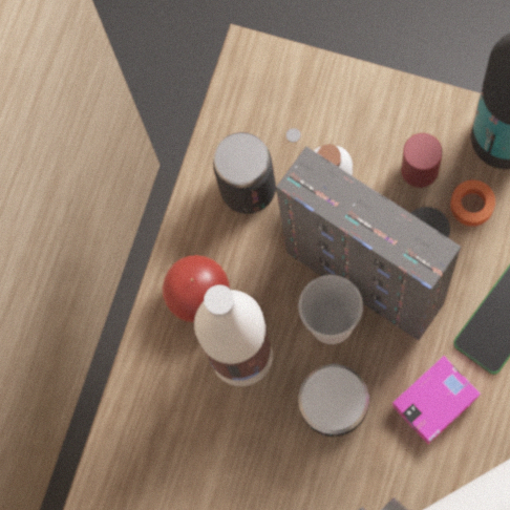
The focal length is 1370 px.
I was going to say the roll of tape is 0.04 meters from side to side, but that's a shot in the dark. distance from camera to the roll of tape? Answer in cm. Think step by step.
Real size ≈ 5.6 cm
Edge pixels: (450, 203), (494, 203)
Size in the image = 494 - 450 = 44 px
Depth = focal length * real size / size in the image = 1370 * 5.6 / 44 = 174.4 cm
